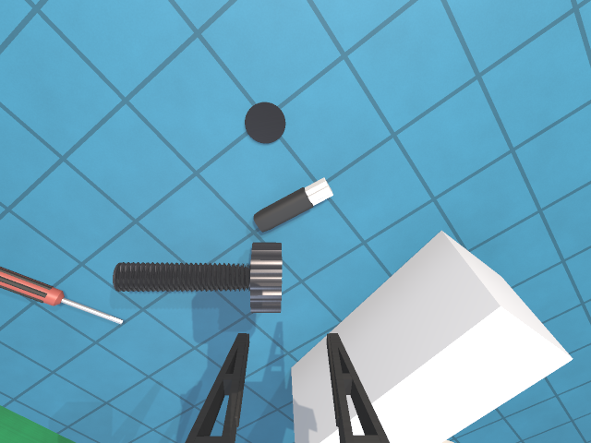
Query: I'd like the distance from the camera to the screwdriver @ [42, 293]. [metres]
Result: 0.264 m
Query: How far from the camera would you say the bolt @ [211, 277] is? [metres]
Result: 0.242 m
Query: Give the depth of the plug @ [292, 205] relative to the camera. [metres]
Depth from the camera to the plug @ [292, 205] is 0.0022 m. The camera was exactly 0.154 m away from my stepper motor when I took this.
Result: I think there's been a mix-up: it looks like 0.238 m, not 0.0022 m.
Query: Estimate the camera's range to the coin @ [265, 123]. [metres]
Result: 0.221 m
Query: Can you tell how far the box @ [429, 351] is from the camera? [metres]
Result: 0.219 m
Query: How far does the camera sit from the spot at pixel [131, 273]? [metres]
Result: 0.239 m
